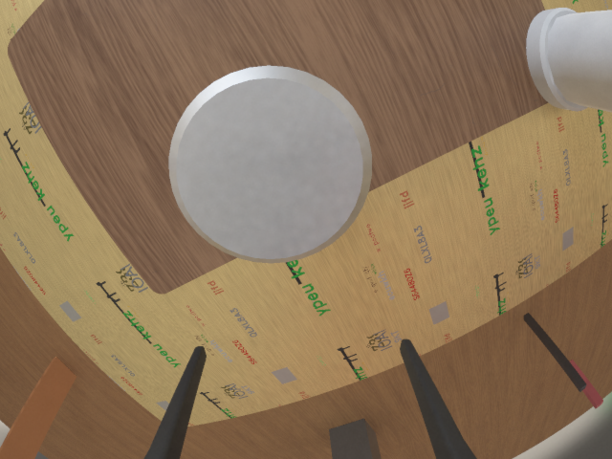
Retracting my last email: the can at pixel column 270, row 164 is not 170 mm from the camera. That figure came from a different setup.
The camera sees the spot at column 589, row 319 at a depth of 1588 mm.
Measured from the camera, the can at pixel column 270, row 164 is 92 mm away.
